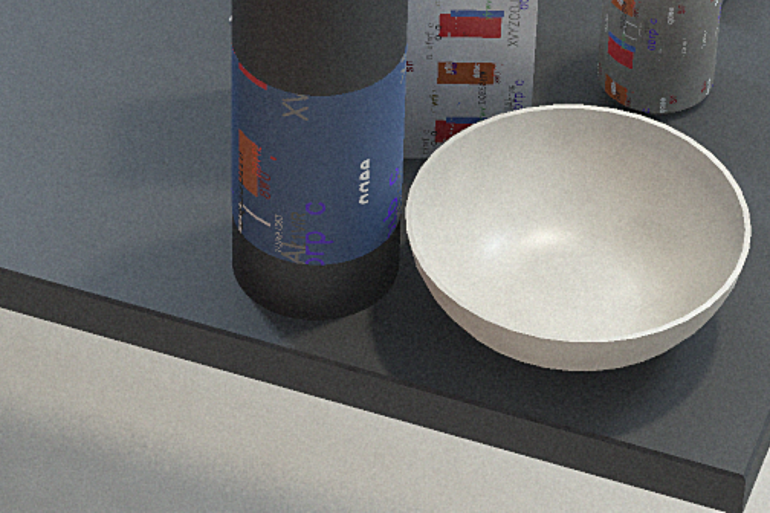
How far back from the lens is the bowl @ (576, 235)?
2.09 m
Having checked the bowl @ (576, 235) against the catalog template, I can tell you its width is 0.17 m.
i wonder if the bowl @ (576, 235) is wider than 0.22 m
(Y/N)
N
